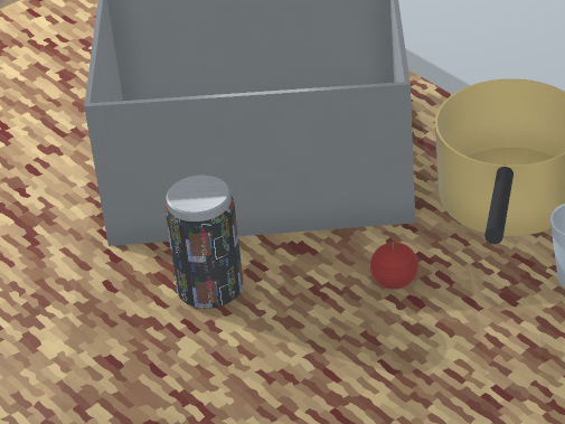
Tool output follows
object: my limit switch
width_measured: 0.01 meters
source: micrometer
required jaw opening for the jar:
0.08 meters
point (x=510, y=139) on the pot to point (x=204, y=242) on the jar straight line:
0.51 meters
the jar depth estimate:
2.06 meters
